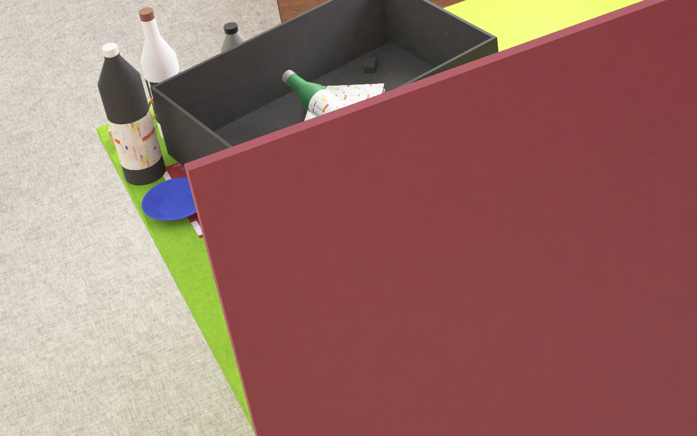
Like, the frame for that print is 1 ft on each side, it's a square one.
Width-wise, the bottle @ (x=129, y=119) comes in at 0.3 ft.
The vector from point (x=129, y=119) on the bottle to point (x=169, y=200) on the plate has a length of 0.6 ft.
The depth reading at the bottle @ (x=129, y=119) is 9.8 ft.
